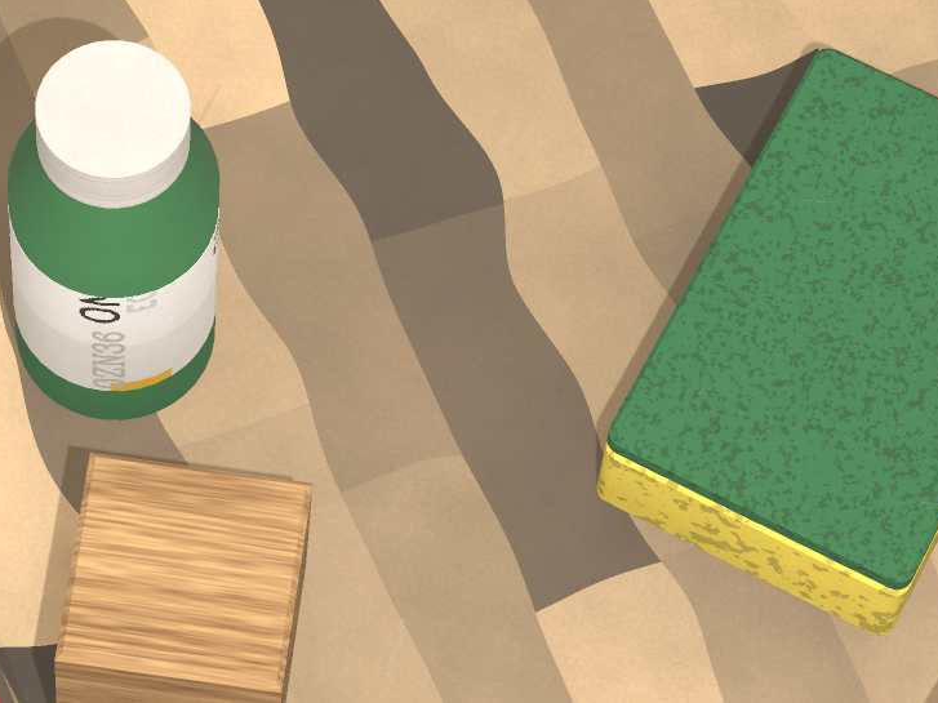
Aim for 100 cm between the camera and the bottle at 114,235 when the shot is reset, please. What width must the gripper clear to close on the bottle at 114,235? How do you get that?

Distance ≈ 93.3 cm
Opposite edges: (9, 230), (218, 230)
Size in the image = 218 − 9 = 209 px
Focal length ≈ 4720 px
Physical size = distance × size in the image / focal length = 93.3 × 209 / 4720 = 4.1 cm
